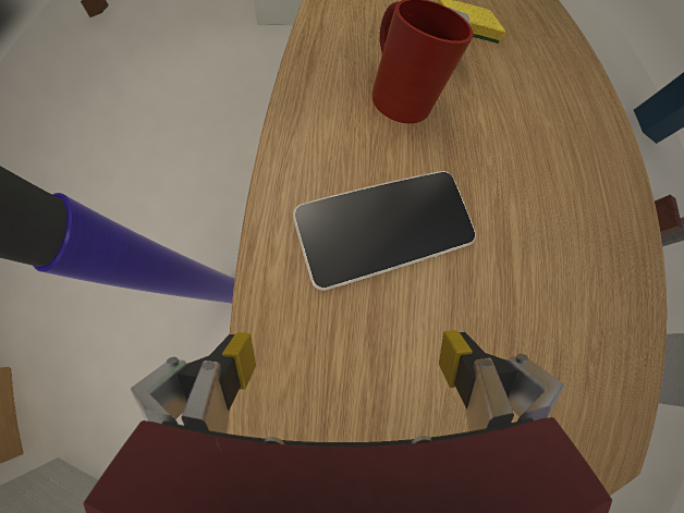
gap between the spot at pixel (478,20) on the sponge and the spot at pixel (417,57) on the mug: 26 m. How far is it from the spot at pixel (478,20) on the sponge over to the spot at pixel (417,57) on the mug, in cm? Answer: I think there's been a mix-up: it looks like 26.5 cm, not 26 m.
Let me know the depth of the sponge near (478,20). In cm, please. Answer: 29.9 cm
